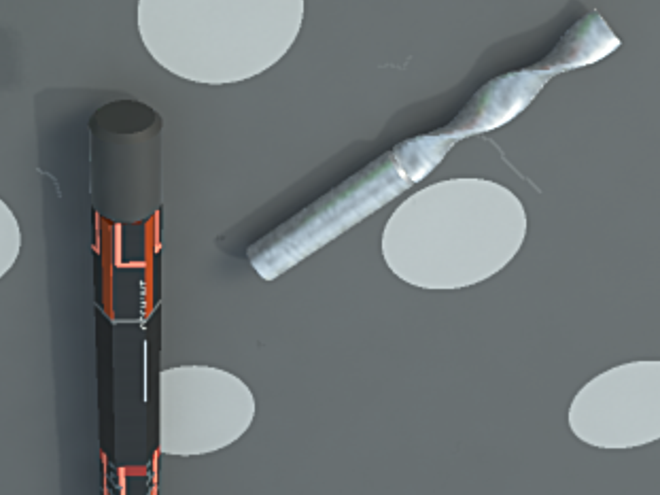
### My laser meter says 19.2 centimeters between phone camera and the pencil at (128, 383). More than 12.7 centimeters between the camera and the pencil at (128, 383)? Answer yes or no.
Yes.

